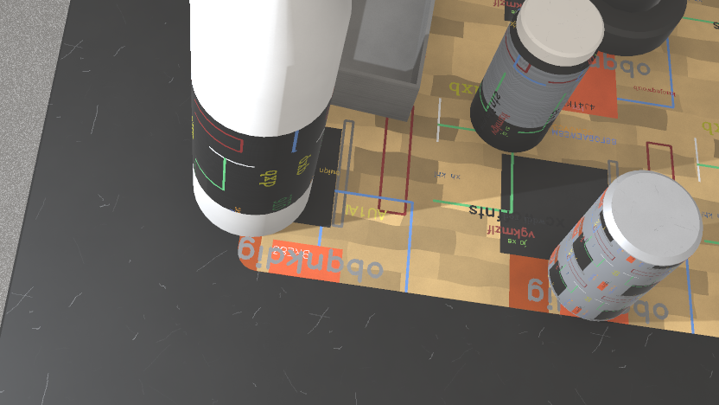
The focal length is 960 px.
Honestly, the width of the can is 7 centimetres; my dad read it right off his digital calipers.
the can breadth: 7 centimetres
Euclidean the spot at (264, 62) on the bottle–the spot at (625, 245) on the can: 29 centimetres
